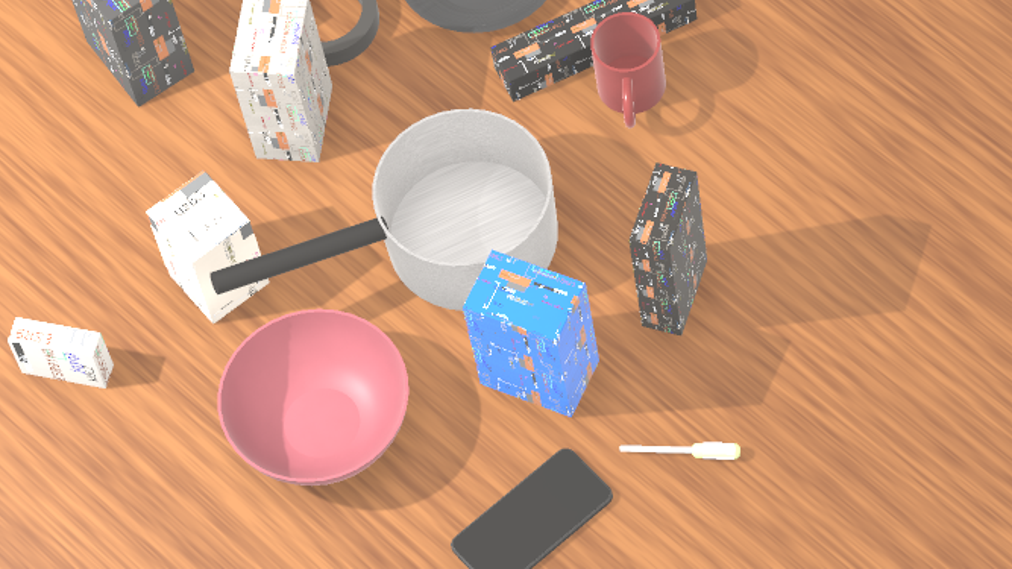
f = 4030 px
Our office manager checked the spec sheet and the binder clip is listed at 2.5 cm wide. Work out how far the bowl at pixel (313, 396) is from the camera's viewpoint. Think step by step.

Physical size ≈ 17.6 cm
Endpoints: (217, 397), (407, 397)
Apparent size = 407 - 217 = 190 px
Distance from the camera = focal length * physical size / apparent size = 4030 * 17.6 / 190 = 373.3 cm
